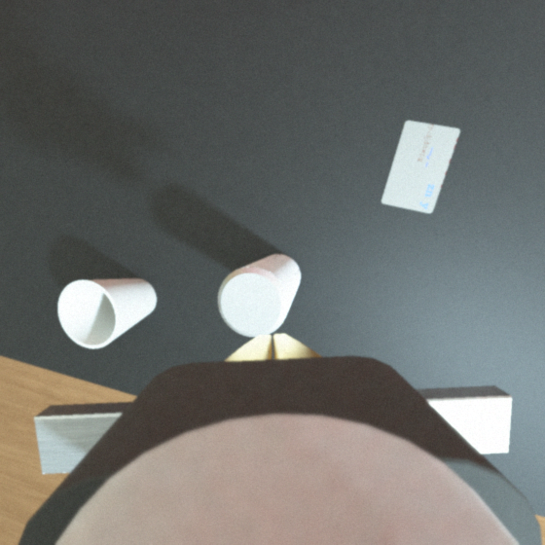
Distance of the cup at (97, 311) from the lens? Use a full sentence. The distance from the camera to the cup at (97, 311) is 318 millimetres.
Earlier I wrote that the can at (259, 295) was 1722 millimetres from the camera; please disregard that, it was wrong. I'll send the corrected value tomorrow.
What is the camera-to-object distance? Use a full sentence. The can at (259, 295) sits 178 millimetres from the camera.
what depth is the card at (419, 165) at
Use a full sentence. The depth of the card at (419, 165) is 266 millimetres.
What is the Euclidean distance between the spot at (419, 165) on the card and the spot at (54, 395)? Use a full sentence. As the crow flies, the spot at (419, 165) on the card to the spot at (54, 395) is 2079 millimetres.
